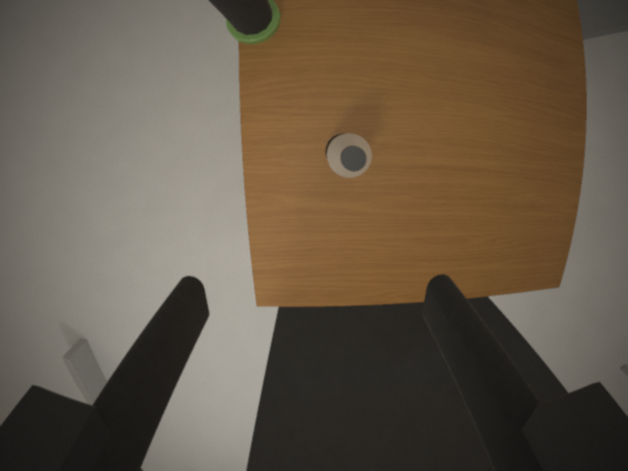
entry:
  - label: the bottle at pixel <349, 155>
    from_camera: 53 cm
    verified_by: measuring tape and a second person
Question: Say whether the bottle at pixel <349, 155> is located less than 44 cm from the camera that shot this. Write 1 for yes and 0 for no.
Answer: 0

